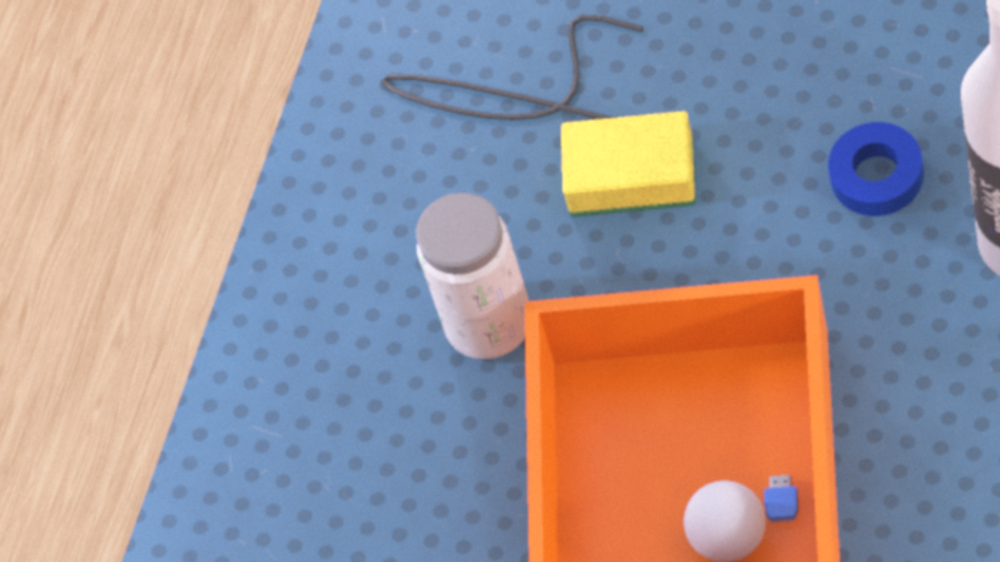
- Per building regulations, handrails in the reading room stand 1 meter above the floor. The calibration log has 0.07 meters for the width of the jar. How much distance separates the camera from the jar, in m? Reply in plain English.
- 3.16 meters.
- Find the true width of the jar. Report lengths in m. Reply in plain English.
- 0.07 meters
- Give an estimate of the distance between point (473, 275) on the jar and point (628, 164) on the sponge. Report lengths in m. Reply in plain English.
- I get 0.2 meters.
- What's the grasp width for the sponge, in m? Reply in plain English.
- 0.1 meters
